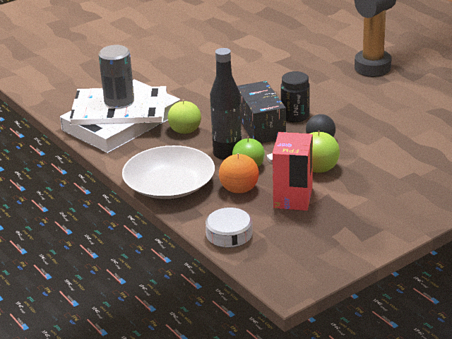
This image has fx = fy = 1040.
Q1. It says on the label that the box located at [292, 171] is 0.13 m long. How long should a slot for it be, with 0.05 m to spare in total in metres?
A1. 0.18

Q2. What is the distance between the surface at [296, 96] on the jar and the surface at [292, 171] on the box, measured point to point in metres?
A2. 0.29

